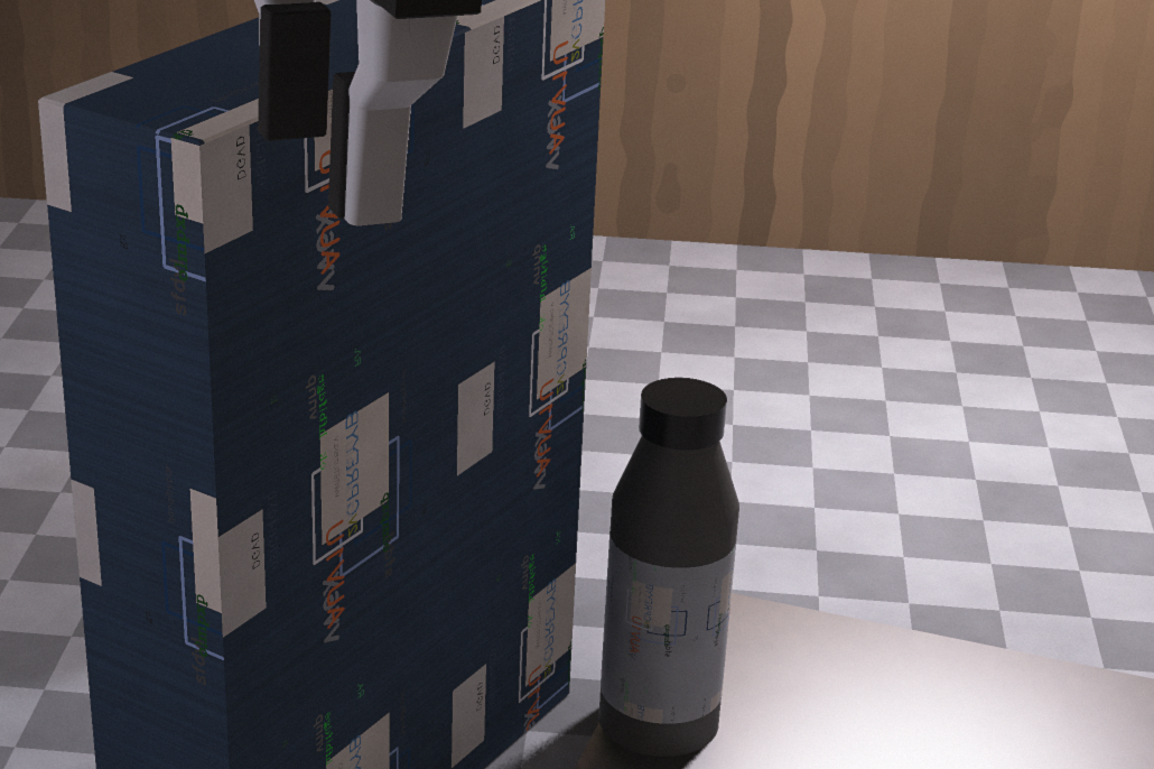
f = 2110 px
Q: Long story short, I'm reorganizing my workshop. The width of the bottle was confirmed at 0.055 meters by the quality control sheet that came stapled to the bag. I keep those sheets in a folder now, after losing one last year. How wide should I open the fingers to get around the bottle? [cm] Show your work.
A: True span = 5.5 cm, as given
There's nothing to calculate: the width is 5.5 cm.
